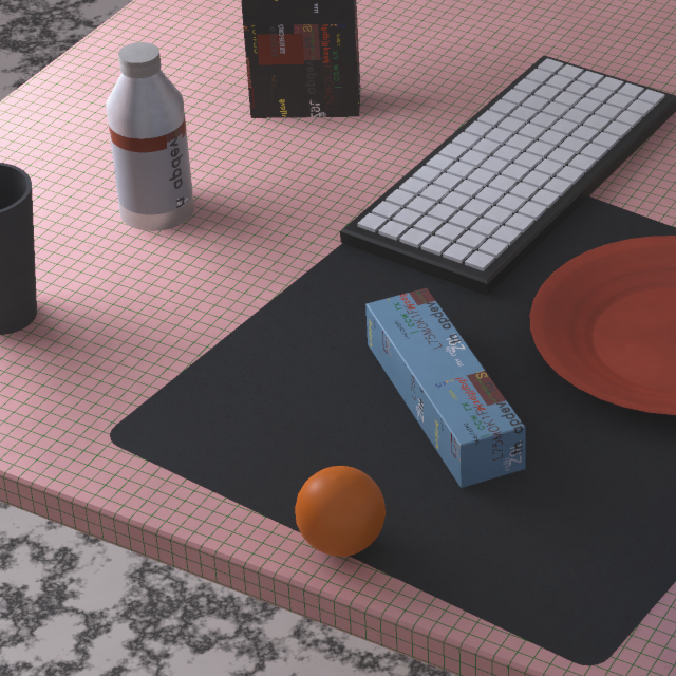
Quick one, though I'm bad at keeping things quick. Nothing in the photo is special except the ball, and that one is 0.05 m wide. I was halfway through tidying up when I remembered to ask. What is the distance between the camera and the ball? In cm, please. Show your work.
Real size = 5.0 cm, as given
Endpoints: (308, 542), (371, 480)
Size in pixels = √((371 - 308)² + (542 - 480)²) = 88 px
Focal length ≈ 2240 px
Depth = focal length · real size / size in pixels = 2240 · 5.0 / 88 = 127.3 cm
